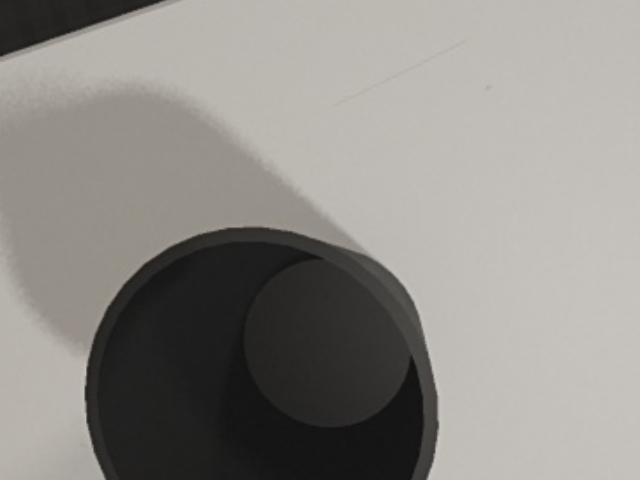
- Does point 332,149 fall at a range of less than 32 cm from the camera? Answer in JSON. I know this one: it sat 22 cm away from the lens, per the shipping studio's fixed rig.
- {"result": true}
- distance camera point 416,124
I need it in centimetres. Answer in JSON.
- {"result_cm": 22}
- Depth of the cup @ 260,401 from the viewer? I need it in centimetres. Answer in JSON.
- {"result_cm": 22}
